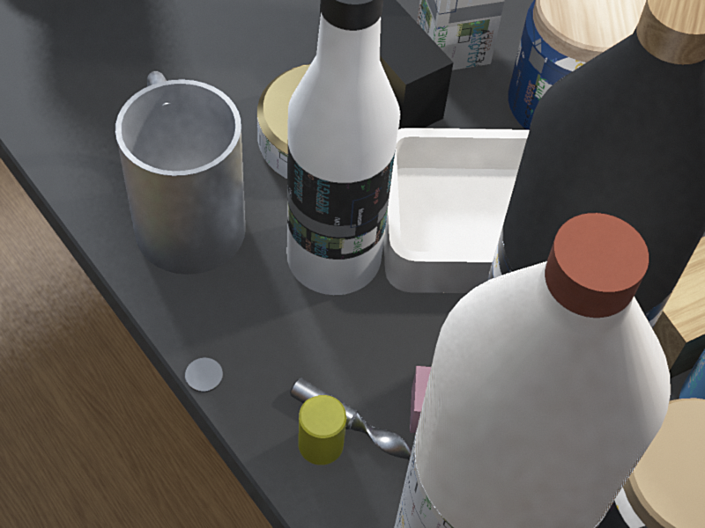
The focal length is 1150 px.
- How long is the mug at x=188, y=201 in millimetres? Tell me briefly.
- Around 121 millimeters long.
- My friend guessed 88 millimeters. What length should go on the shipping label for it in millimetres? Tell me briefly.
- Roughly 121 millimeters.
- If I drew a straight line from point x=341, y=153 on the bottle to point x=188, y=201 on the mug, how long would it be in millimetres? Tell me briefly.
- Roughly 107 millimeters in a straight line.
